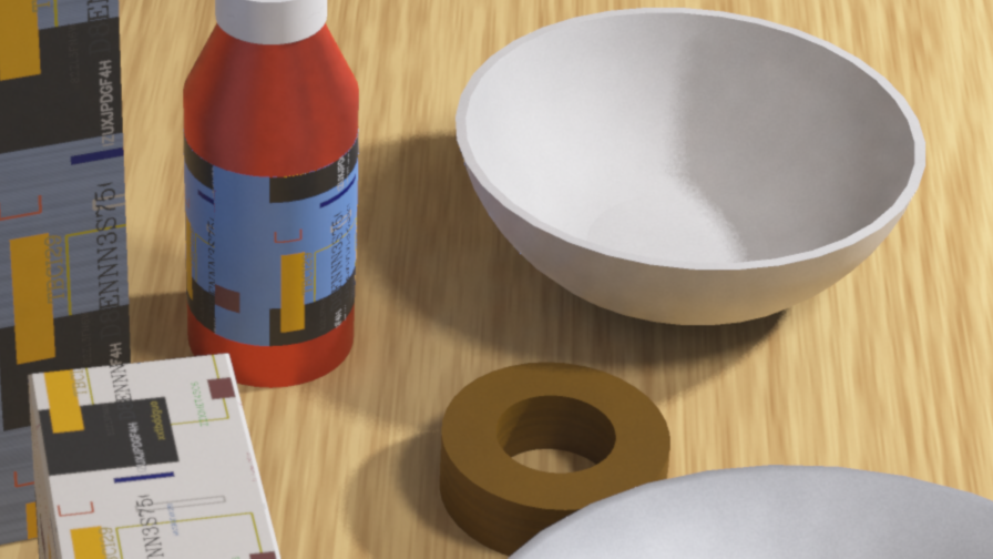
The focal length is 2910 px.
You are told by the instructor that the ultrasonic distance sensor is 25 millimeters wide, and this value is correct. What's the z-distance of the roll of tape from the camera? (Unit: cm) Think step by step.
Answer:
Actual size ≈ 6.3 cm
Edges: (440, 493), (643, 393)
Apparent size = √((643 - 440)² + (493 - 393)²) = 226 px
Depth = focal length · actual size / apparent size = 2910 · 6.3 / 226 = 81.1 cm
